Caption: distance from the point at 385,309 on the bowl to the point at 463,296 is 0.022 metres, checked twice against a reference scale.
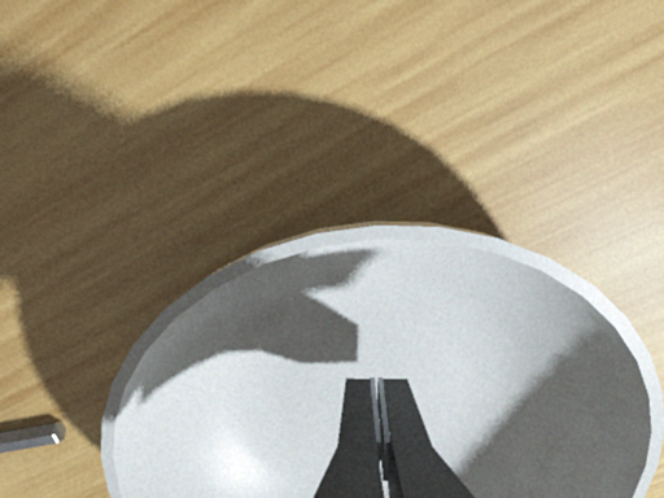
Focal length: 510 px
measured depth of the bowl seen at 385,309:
0.147 metres
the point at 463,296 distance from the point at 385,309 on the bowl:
0.022 metres
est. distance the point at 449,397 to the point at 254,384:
0.061 metres
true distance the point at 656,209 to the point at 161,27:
0.135 metres
